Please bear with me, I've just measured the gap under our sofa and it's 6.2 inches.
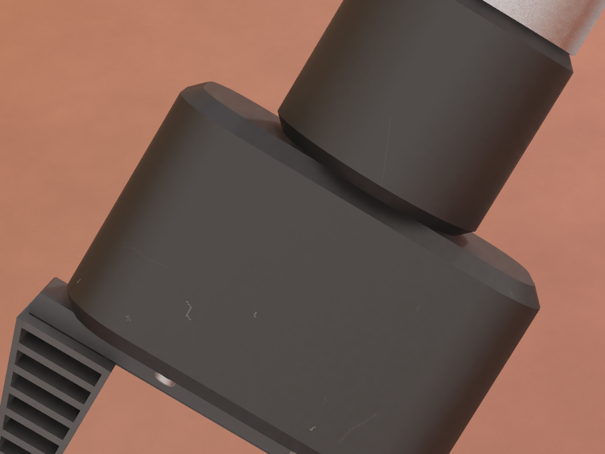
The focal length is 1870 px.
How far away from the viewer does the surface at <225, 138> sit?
15.4 inches.

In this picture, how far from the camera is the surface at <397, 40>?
15.2 inches.

